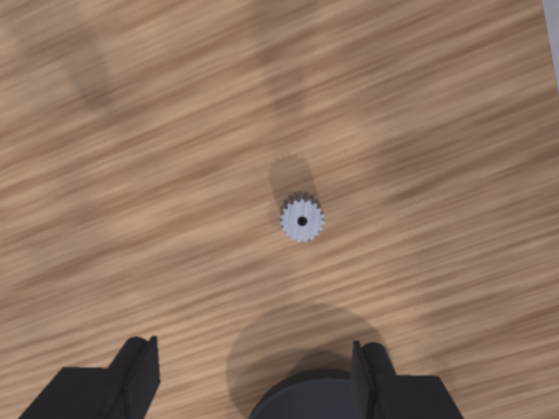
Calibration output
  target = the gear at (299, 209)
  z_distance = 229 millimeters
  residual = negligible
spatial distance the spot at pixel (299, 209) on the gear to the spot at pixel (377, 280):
82 millimeters
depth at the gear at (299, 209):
229 millimeters
